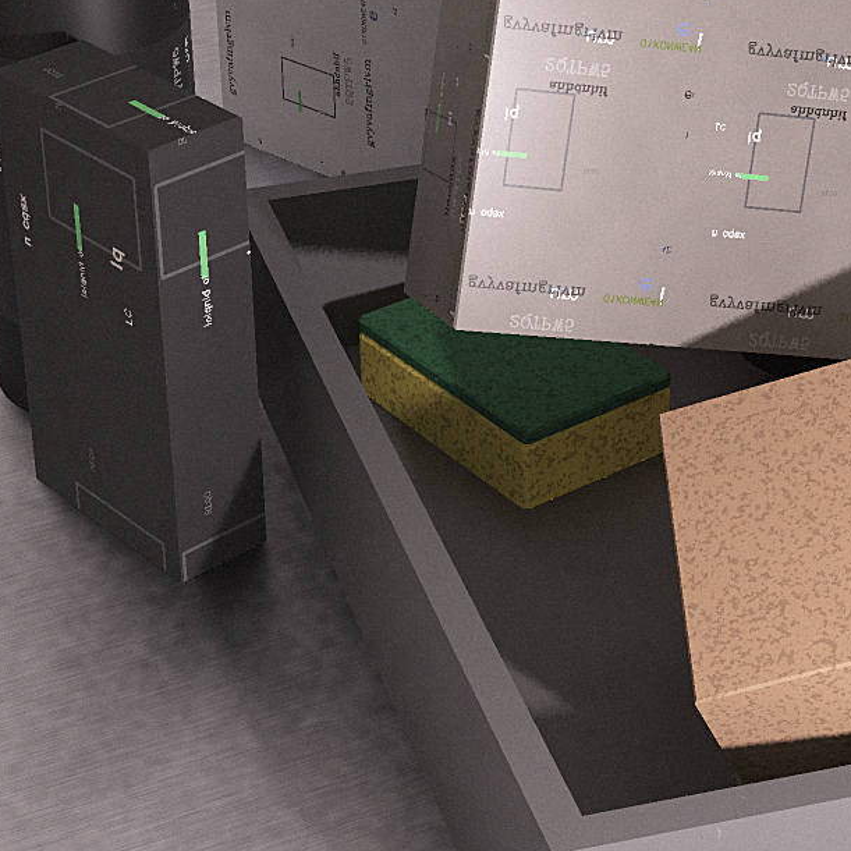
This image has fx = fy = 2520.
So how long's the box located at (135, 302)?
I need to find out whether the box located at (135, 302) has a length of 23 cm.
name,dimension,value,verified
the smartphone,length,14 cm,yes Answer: around 18 cm
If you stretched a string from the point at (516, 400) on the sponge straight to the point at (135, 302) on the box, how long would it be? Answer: 16 cm or so.
